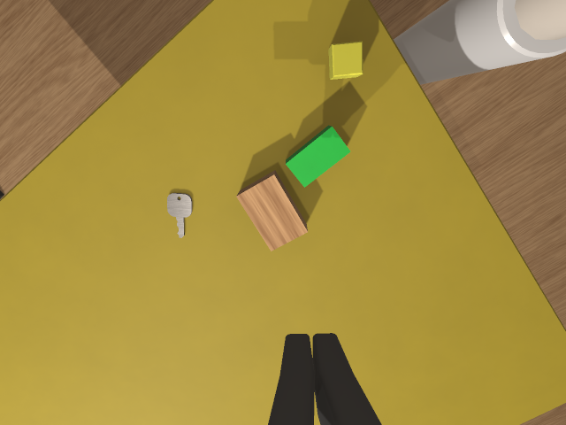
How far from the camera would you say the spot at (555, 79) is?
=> It's about 114 centimeters away.
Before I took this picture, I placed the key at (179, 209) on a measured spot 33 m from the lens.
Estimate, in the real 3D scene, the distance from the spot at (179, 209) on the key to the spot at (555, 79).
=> I get 144.2 centimeters.
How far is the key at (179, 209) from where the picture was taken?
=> I think there's been a mix-up: it looks like 33.1 centimeters, not 33 m.
